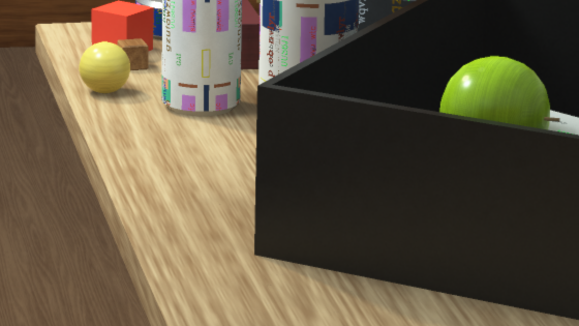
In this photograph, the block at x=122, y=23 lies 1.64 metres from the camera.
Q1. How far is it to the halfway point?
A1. 0.82 metres

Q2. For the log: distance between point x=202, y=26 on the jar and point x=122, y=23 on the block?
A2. 0.16 metres

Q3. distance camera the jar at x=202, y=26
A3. 1.49 metres

